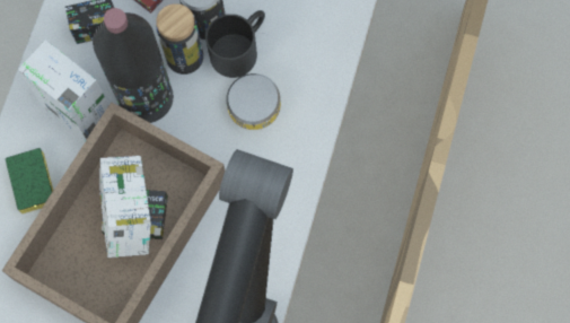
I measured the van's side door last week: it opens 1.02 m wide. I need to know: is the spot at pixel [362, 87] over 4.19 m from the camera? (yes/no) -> No
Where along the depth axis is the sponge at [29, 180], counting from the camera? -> 1.81 m
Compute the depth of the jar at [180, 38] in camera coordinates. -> 1.75 m
